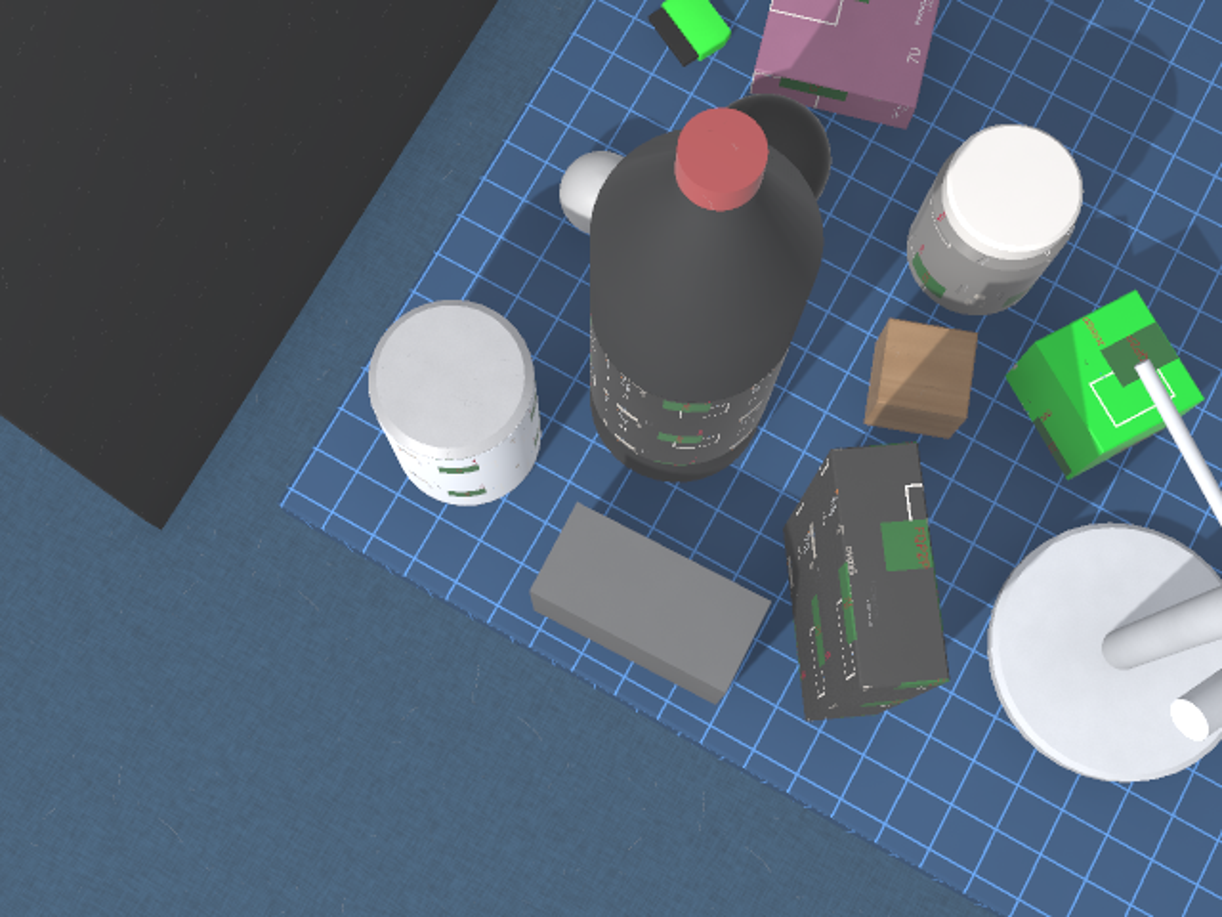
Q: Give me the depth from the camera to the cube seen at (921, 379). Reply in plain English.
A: 80.7 centimeters from the camera.
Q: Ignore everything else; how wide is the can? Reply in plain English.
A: Approximately 7.1 centimeters.
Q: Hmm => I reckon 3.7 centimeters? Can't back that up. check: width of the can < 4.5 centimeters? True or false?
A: False
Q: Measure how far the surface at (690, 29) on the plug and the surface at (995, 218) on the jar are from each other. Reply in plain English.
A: ~21.3 centimeters
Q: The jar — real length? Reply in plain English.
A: Probably 10.4 centimeters.
